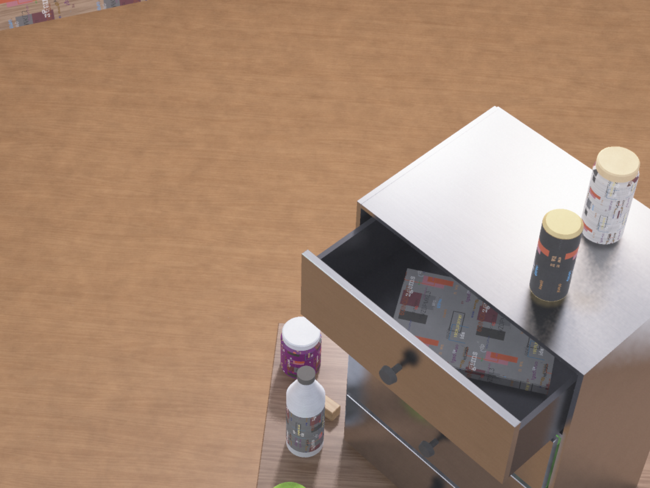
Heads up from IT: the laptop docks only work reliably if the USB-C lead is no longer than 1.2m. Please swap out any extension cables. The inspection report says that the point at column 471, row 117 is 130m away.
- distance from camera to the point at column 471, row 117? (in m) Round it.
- That 130m doesn't fit this picture. I'd estimate 4.2m.
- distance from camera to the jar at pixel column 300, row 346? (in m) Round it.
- 2.4m, roughly.
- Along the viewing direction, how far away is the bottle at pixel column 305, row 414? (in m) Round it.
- Roughly 2.3m from the viewpoint.
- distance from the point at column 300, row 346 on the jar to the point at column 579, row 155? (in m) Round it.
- Estimated: 1.9m.
